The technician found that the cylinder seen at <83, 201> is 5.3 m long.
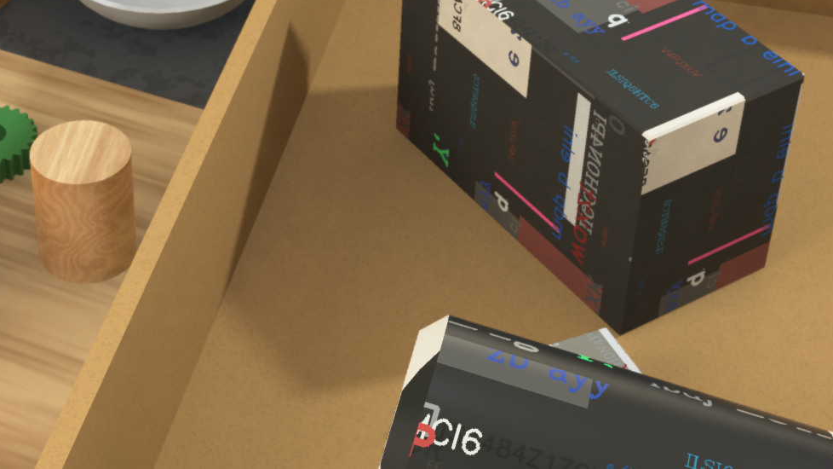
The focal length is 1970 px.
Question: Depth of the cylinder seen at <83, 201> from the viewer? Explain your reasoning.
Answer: 5.3 m can't be right, so I'll go by the picture.
Real span ≈ 5.3 cm
Endpoints: (78, 121), (89, 282)
Span in pixels = √((89 - 78)² + (282 - 121)²) = 161 px
Distance = focal length × real span / span in pixels = 1970 × 5.3 / 161 = 64.9 cm
